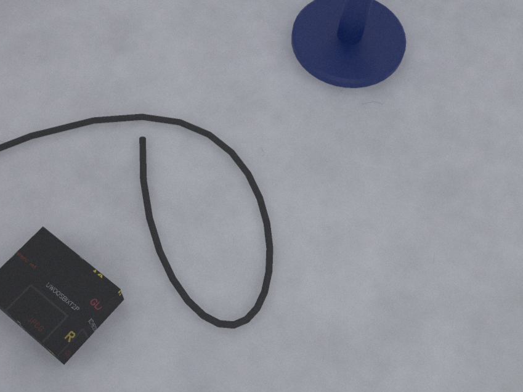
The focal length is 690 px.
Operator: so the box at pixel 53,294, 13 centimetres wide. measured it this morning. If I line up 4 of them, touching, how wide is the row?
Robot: 52 centimetres.
